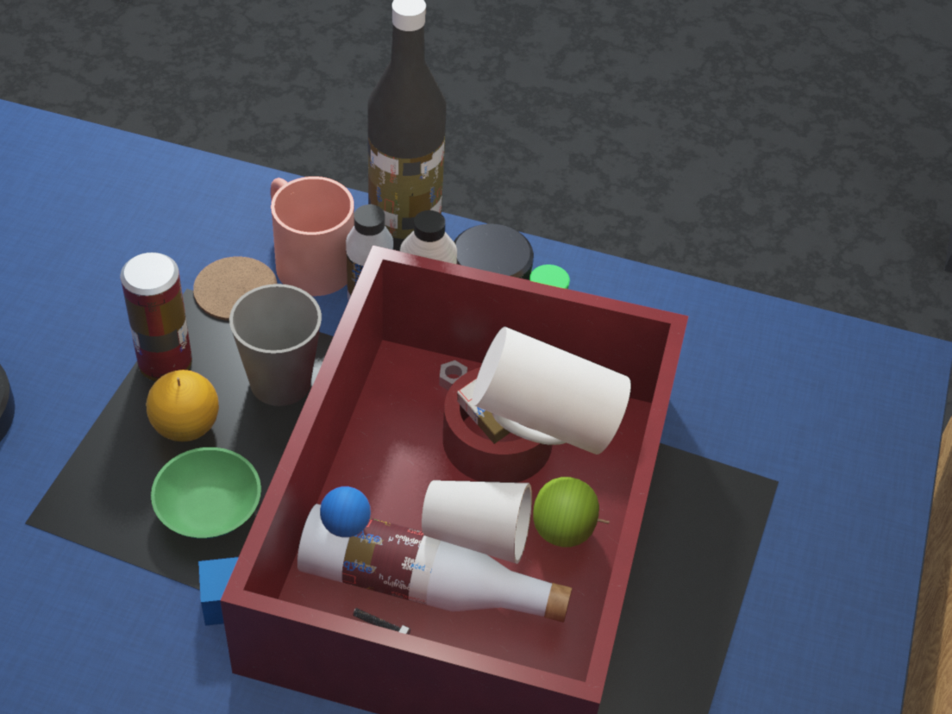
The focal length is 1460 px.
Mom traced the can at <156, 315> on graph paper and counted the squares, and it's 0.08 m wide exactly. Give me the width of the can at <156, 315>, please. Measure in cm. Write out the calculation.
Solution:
Real span: about 8.0 cm (given)
Answer: 8.0 cm
